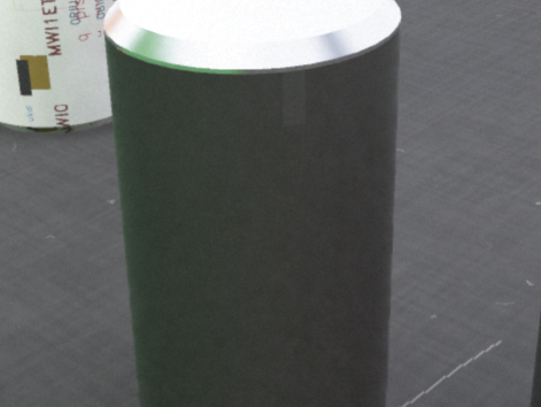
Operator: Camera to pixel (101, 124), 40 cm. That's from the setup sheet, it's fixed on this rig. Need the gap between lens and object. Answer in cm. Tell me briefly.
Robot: 40 cm from the camera.
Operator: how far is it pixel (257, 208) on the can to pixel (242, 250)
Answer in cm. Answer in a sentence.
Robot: I get 0.9 cm.
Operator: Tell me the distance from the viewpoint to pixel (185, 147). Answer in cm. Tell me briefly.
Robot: 19.4 cm from the camera.
